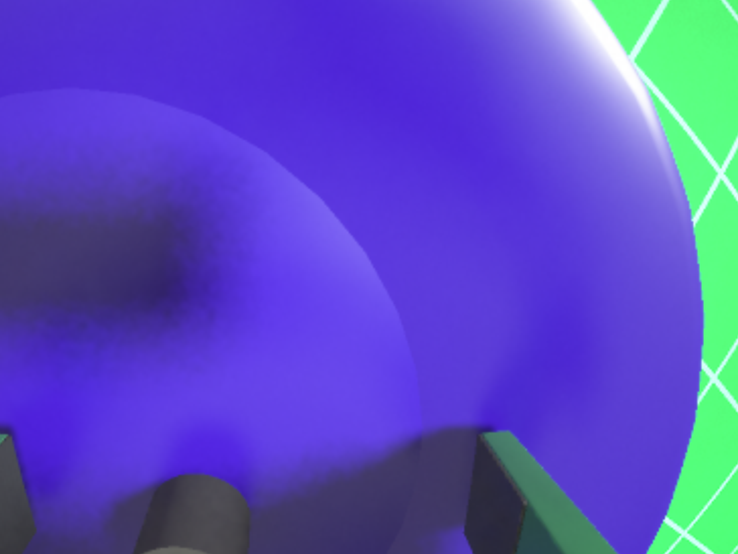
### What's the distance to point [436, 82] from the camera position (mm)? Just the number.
72

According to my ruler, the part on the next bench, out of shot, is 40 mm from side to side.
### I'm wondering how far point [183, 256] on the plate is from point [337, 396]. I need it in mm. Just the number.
34

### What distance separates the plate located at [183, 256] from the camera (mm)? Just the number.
79

